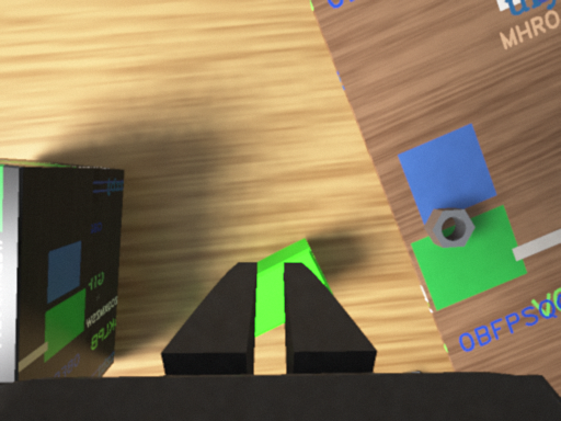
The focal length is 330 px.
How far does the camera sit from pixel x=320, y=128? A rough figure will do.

17 cm.

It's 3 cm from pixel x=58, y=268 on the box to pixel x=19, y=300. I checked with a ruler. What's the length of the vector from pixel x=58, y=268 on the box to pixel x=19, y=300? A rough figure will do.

3 cm.

